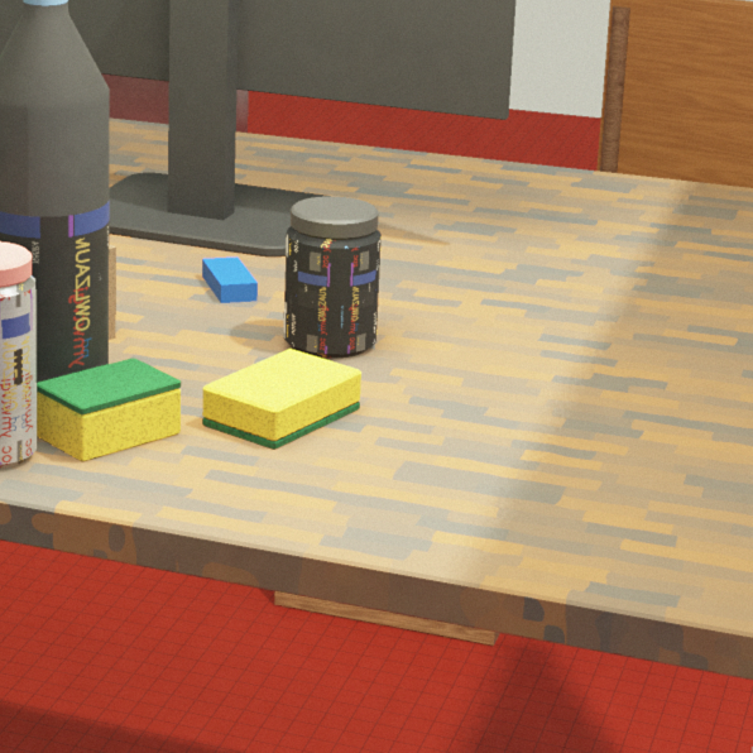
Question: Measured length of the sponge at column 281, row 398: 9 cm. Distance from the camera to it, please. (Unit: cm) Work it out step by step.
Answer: Real size: about 9.0 cm, as given
Endpoints: (213, 429), (352, 369)
Size in pixels = sqrt((352 - 213)^2 + (429 - 369)^2) = 151 px
Focal length: about 2230 px
Depth = focal length * real size / size in pixels = 2230 * 9.0 / 151 = 132.9 cm
